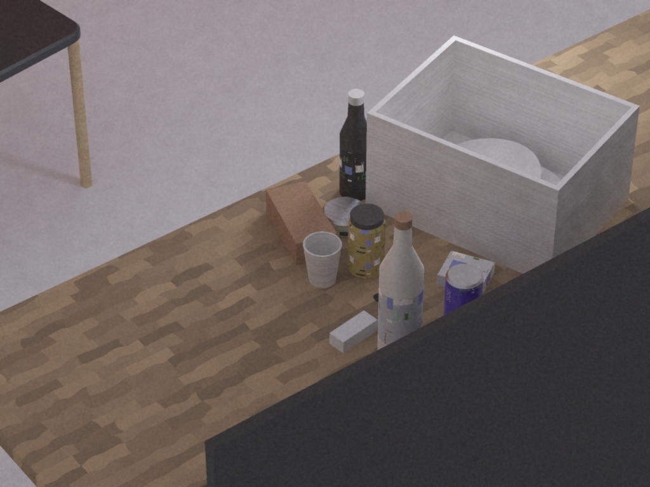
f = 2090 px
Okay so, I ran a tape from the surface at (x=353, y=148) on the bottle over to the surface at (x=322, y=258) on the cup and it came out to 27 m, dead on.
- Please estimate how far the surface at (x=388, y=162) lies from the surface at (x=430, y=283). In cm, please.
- About 24 cm
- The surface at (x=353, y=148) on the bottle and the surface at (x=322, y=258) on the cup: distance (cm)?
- That 27 m doesn't fit this picture. I'd estimate 27 cm.
